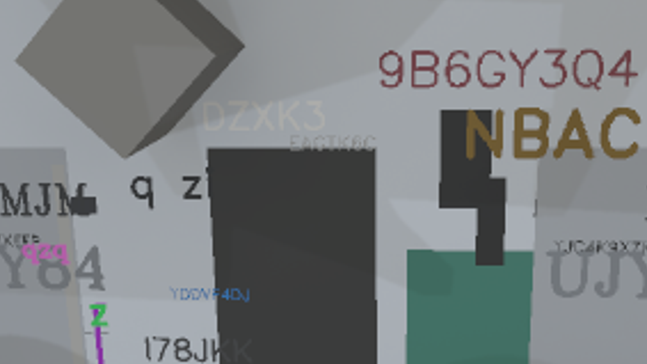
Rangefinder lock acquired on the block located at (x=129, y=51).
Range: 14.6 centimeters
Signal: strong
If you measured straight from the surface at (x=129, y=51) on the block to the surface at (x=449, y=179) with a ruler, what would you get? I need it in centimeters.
7.2 centimeters

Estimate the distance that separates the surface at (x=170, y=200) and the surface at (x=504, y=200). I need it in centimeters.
7.5 centimeters

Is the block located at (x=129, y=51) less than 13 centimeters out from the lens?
no

